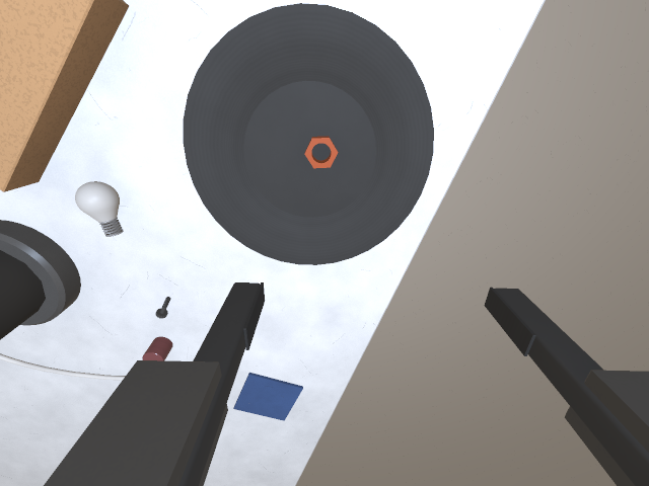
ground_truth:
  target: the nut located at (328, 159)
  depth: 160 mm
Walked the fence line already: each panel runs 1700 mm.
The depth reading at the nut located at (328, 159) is 160 mm.
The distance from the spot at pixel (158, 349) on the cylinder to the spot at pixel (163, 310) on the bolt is 33 mm.
